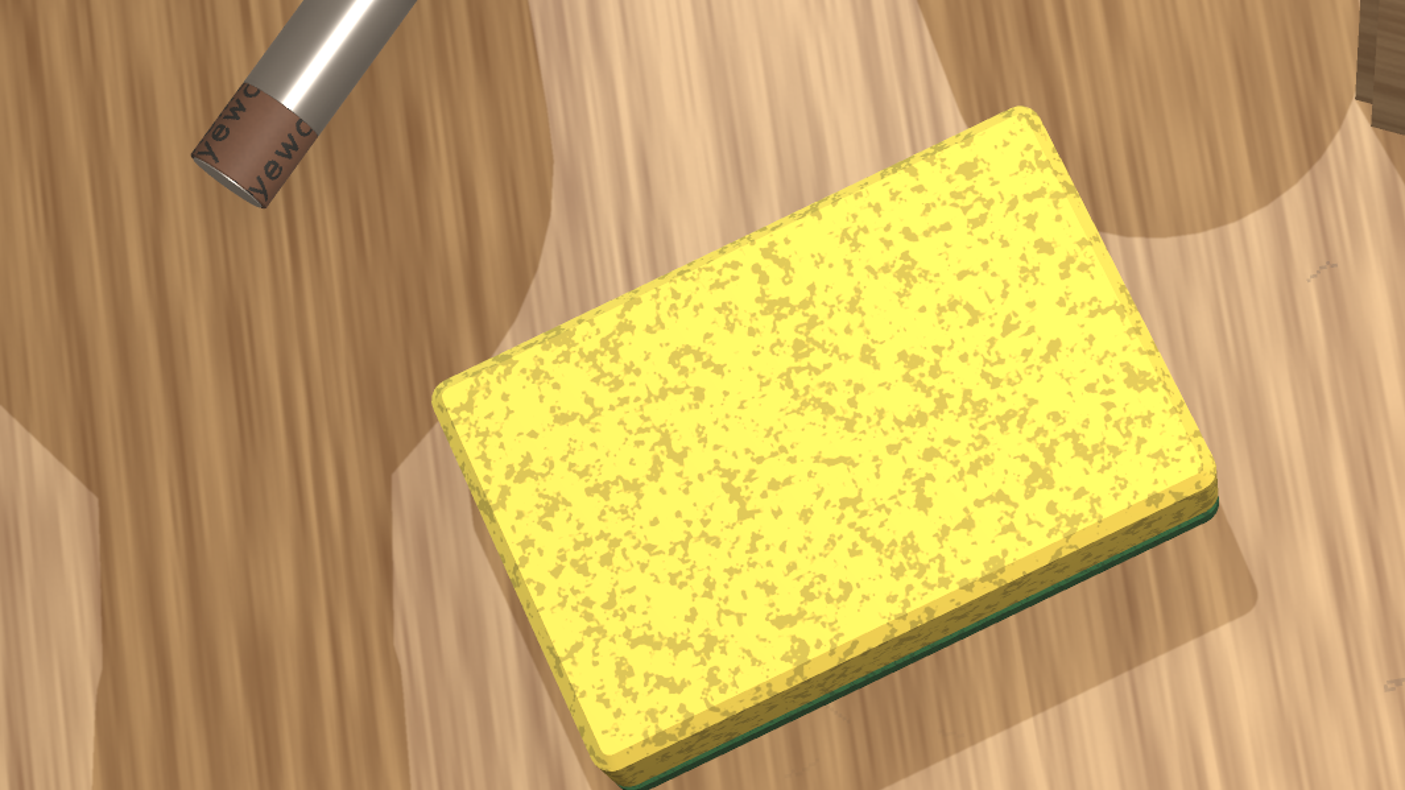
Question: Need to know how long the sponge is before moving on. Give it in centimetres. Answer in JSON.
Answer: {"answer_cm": 9.9}

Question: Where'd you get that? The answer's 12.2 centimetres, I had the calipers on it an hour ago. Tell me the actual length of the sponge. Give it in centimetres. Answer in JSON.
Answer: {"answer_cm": 12.2}

